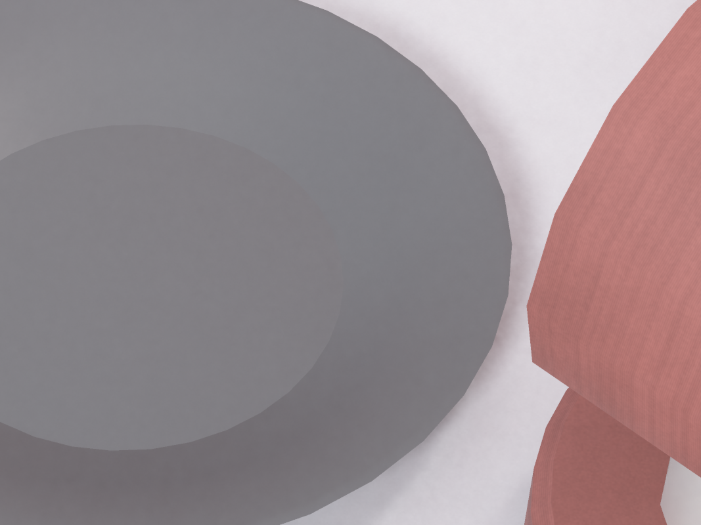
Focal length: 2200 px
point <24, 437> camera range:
20.3 inches
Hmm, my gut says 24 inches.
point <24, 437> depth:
20.3 inches
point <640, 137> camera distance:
15.5 inches
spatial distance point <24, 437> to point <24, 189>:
3.1 inches
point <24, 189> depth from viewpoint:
22.3 inches
